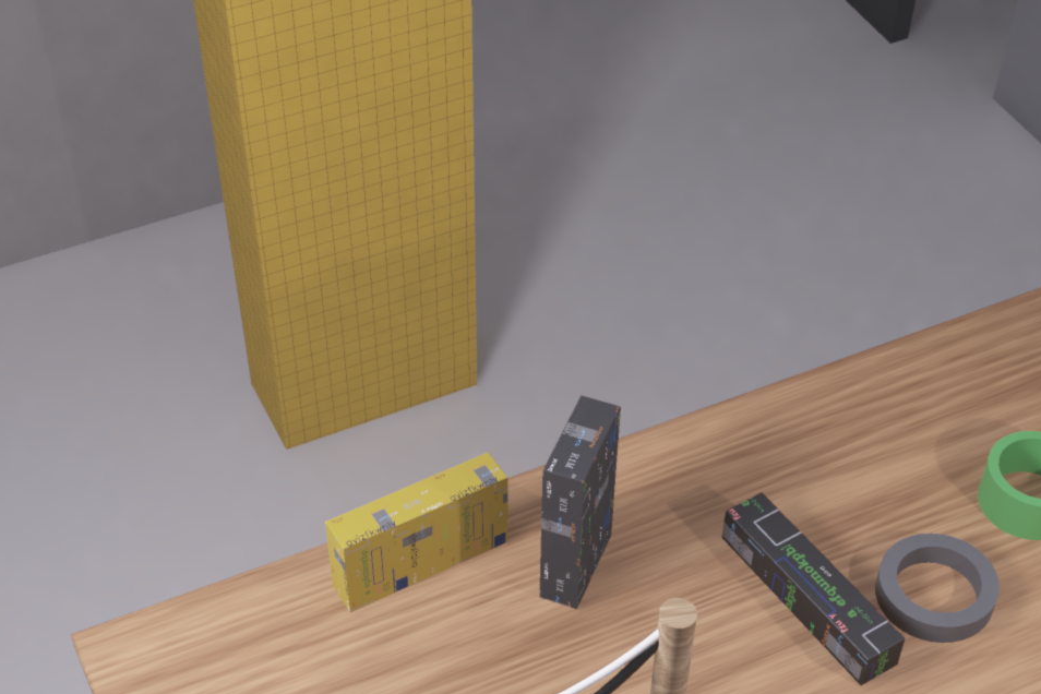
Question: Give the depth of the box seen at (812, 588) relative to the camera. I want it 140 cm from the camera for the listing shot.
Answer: 158 cm

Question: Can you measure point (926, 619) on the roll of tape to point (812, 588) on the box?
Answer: 10 cm

